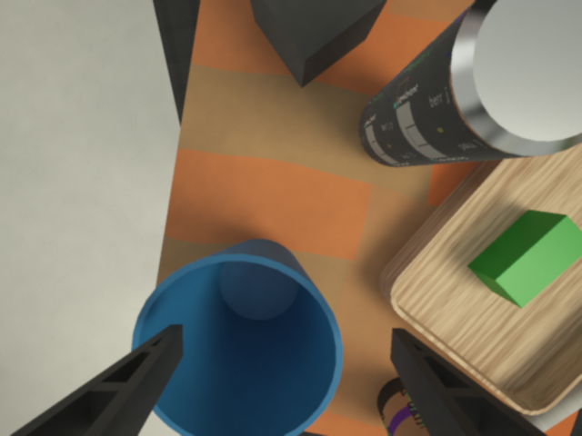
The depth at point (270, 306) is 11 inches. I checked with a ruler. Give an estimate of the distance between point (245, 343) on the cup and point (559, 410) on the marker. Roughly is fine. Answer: 11 inches.
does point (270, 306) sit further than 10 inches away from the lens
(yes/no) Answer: Yes.
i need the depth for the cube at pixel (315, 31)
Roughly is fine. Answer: 8 inches.
